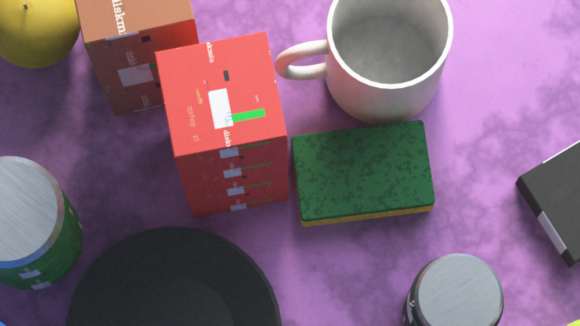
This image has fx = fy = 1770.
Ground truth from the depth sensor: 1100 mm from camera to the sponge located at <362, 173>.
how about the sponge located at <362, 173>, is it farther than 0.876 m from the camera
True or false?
True.
